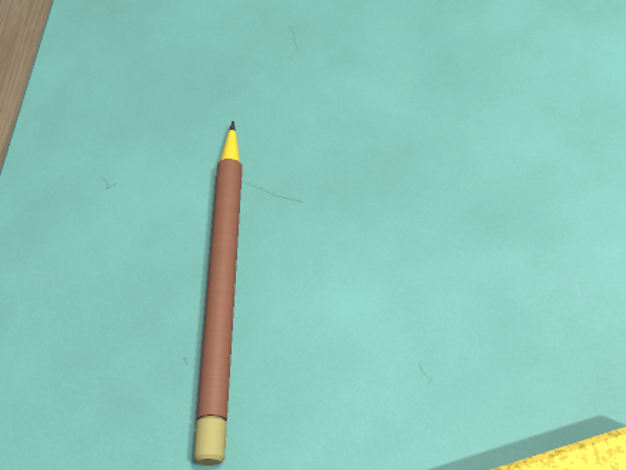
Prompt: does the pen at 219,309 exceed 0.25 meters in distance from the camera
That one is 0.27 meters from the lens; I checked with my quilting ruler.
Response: yes

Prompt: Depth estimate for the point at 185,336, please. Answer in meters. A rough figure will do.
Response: roughly 0.28 meters

